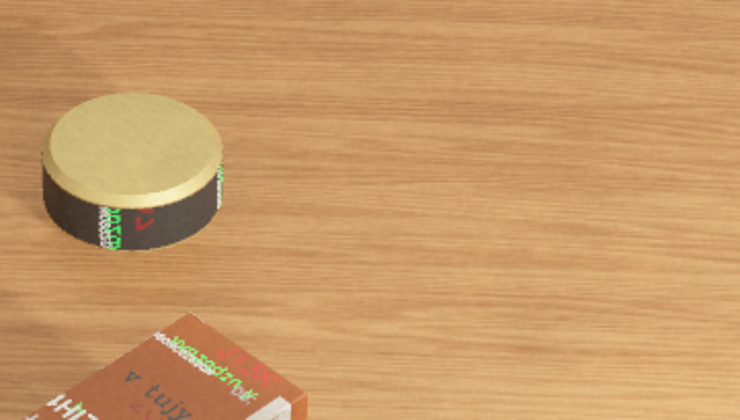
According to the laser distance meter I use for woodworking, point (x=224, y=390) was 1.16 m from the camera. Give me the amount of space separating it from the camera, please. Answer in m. 1.16 m.
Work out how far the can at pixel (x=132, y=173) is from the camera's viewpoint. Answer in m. 1.31 m.
